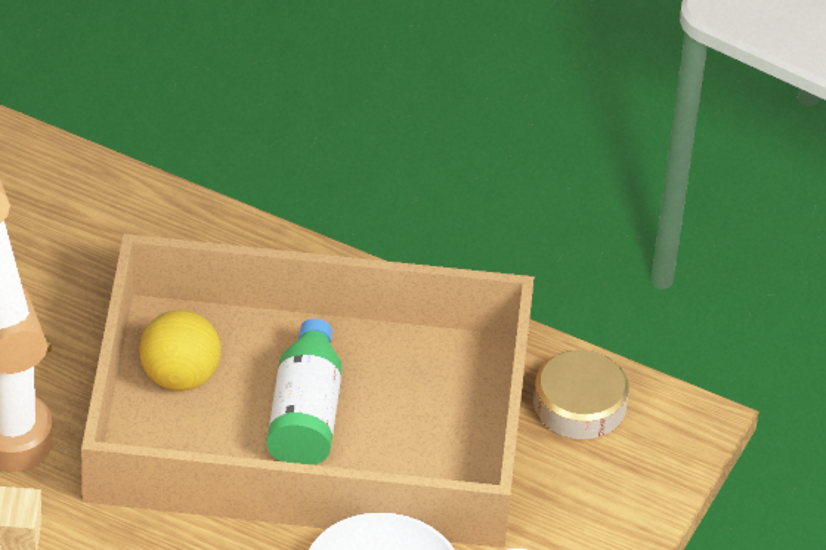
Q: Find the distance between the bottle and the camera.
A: It's roughly 375 cm from the lens.
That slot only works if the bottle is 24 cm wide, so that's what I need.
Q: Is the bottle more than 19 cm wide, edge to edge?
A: no
